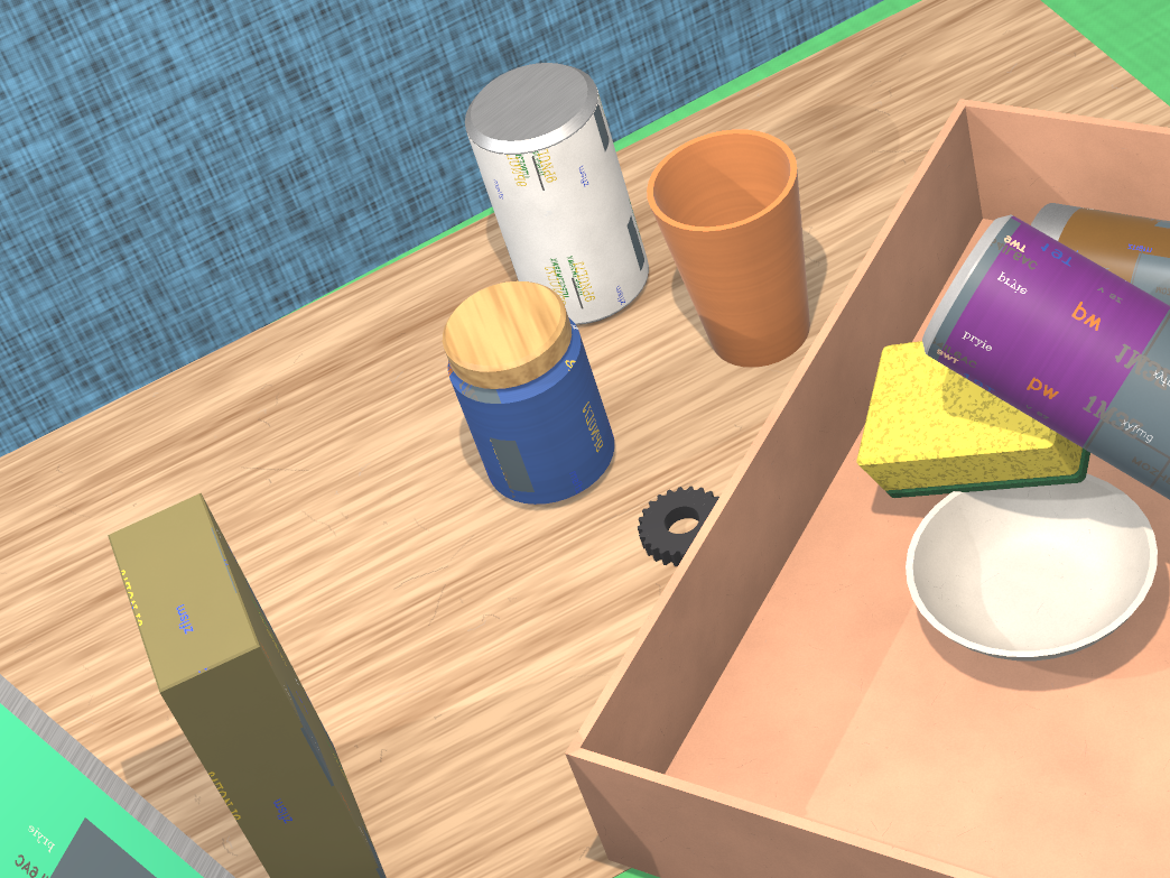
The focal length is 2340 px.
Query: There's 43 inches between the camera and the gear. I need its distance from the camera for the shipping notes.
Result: 43 inches
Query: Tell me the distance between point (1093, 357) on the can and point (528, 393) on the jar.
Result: 10.4 inches
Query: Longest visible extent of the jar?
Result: 4.2 inches
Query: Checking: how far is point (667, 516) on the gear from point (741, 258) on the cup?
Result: 4.9 inches
